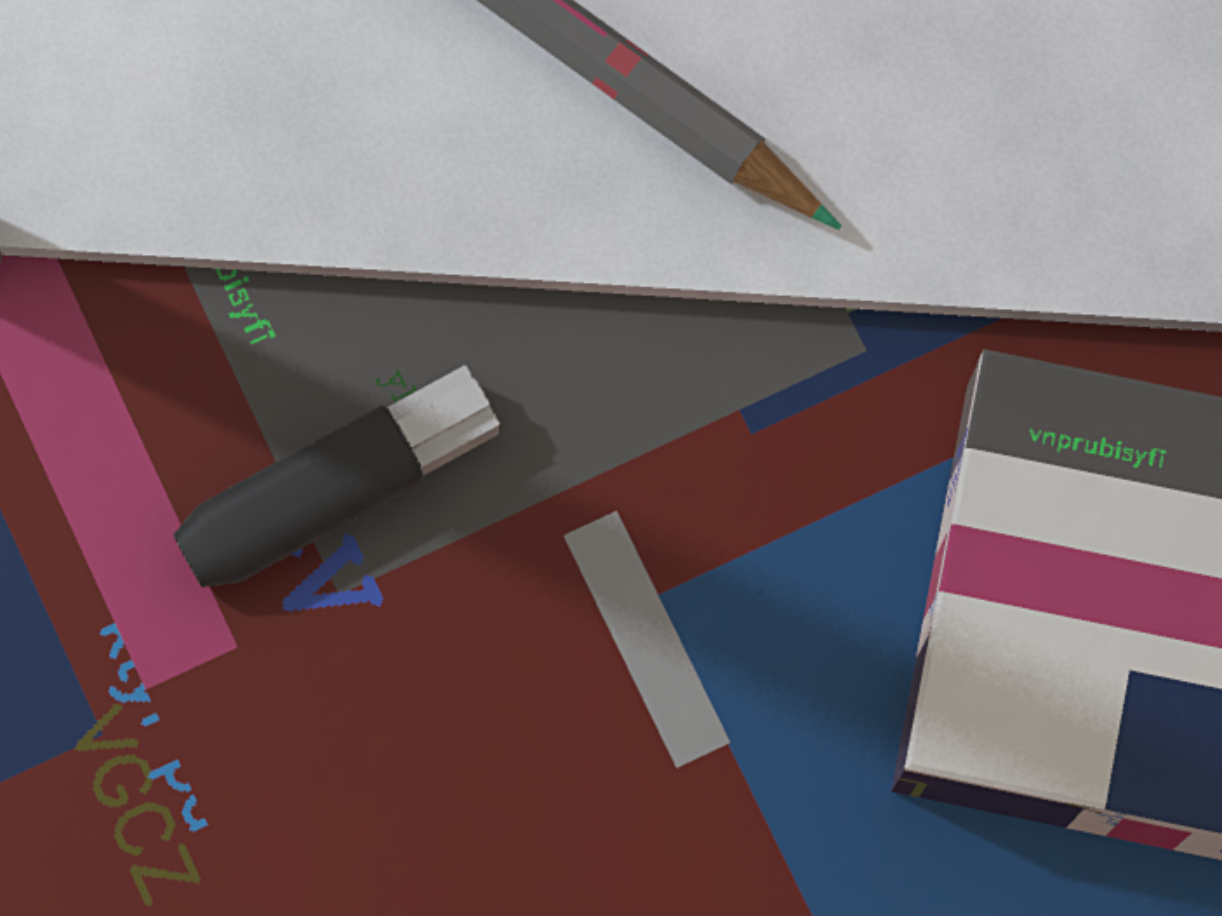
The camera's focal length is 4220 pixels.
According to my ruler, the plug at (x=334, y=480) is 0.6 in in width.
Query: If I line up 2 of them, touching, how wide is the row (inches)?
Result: 1.2 in
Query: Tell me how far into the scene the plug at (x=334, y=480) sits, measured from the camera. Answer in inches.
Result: roughly 29.7 in
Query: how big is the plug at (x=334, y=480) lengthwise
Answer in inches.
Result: roughly 2.4 in
